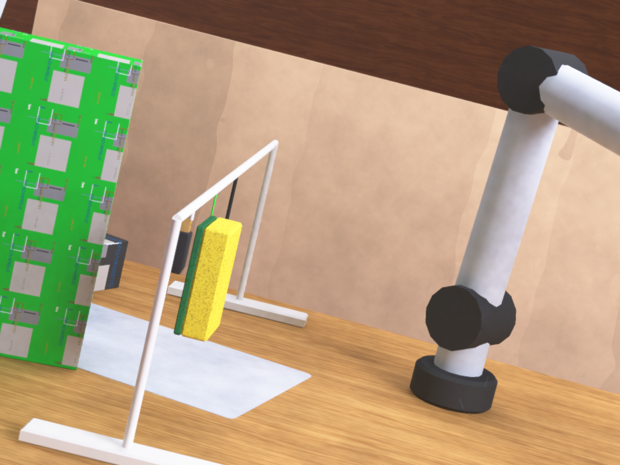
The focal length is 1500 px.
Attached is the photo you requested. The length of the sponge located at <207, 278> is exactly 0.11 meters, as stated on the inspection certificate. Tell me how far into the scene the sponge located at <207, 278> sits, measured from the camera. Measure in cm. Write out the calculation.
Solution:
True size ≈ 11.0 cm, as given
Edges: (194, 338), (221, 218)
Apparent size = √((221 − 194)² + (338 − 218)²) = 123 px
Distance = focal length × true size ÷ apparent size = 1500 × 11.0 ÷ 123 = 134.1 cm
